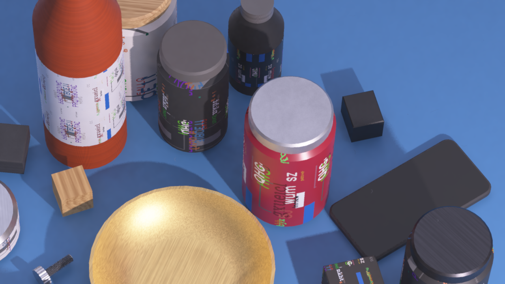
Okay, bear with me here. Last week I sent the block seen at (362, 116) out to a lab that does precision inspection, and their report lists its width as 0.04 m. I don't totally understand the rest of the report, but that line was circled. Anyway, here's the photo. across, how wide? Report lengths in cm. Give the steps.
Real size ~ 4.0 cm (your figure)
Answer: 4.0 cm
